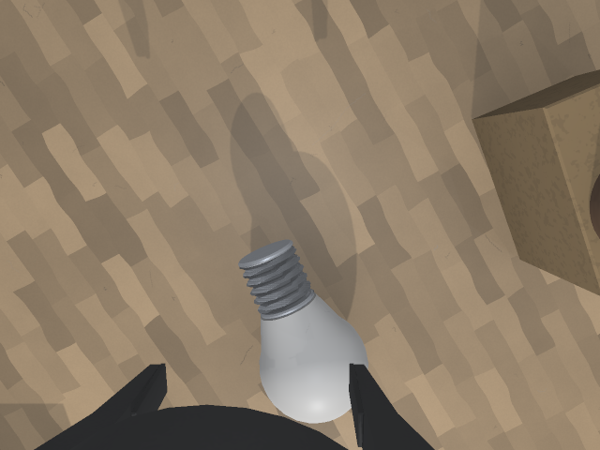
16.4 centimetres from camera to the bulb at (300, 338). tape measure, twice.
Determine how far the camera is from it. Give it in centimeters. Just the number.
16.4
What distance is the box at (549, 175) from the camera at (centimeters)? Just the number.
14.9
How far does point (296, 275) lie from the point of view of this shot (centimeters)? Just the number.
17
